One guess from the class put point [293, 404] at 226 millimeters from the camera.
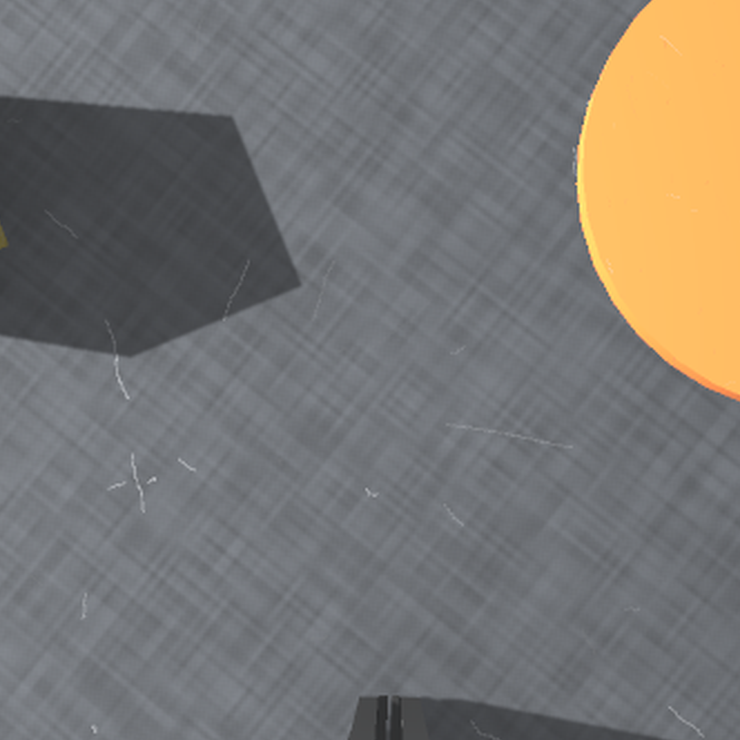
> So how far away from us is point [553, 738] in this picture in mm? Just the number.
112
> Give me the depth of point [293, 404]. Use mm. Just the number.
123
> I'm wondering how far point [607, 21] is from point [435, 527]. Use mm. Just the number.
102
